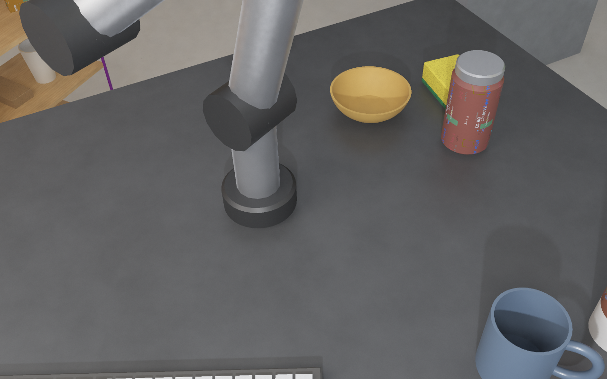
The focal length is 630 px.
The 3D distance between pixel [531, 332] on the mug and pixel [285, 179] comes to 32 centimetres.
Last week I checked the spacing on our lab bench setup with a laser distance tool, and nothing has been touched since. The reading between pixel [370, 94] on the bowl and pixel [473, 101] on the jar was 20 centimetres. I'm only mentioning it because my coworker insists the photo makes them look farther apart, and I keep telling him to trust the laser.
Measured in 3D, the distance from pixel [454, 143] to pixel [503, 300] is 29.4 centimetres.
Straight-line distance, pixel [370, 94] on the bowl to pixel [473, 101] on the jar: 20 centimetres.
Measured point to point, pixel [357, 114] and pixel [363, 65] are 17.4 centimetres apart.
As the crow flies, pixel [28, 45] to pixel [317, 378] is 139.4 centimetres.
